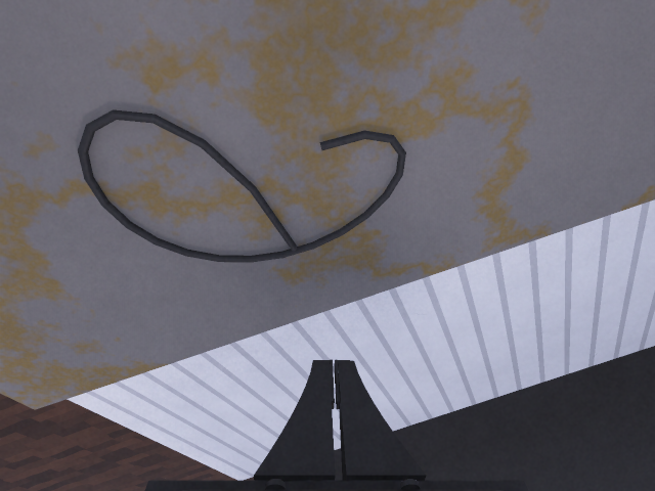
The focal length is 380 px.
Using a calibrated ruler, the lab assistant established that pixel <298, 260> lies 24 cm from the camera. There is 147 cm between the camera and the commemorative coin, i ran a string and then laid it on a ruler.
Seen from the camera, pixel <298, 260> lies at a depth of 24 cm.
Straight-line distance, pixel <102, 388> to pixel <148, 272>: 14 cm.
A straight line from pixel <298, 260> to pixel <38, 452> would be 242 cm long.
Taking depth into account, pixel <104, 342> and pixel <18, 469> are 251 cm apart.
